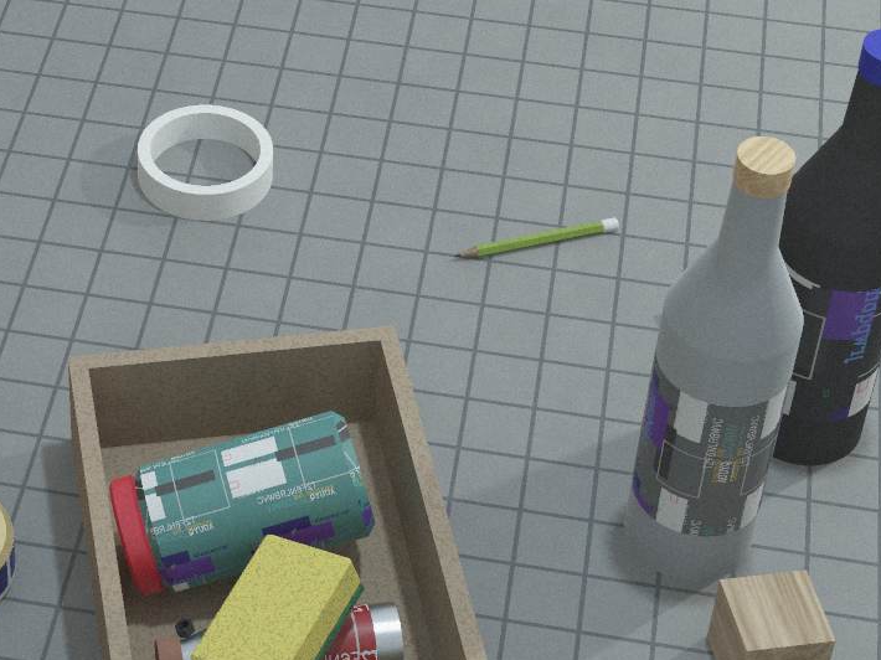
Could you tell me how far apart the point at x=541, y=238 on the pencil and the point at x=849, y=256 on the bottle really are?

0.29 m

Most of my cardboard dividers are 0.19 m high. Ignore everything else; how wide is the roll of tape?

0.09 m

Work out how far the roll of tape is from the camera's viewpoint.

1.71 m

